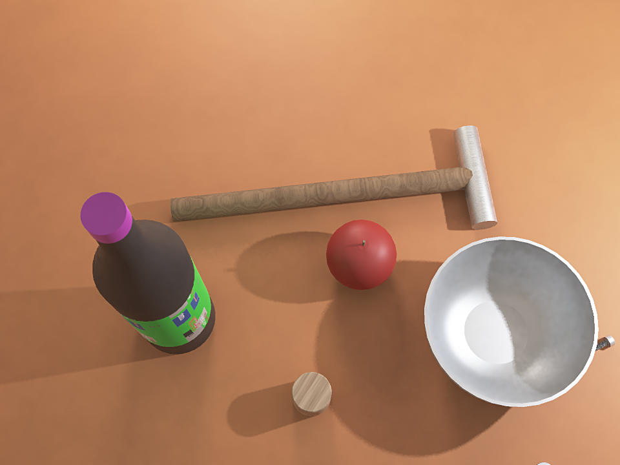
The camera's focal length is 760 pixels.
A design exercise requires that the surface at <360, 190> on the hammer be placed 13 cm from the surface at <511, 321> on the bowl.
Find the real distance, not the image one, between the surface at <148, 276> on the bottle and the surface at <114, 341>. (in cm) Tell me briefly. Estimated: 23.2 cm.
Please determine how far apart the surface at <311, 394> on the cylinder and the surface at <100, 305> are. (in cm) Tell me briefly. 23.9 cm or so.
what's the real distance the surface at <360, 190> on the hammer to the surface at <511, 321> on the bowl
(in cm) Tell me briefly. Just about 20.5 cm.
